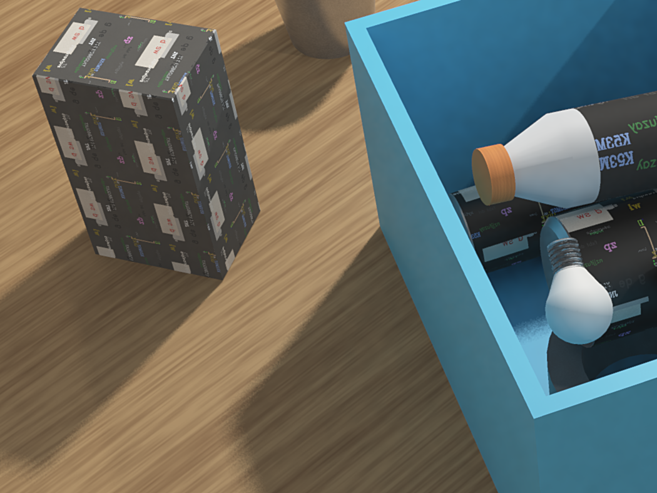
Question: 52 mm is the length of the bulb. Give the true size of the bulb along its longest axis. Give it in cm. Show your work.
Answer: True span = 5.2 cm (given)
Answer: 5.2 cm
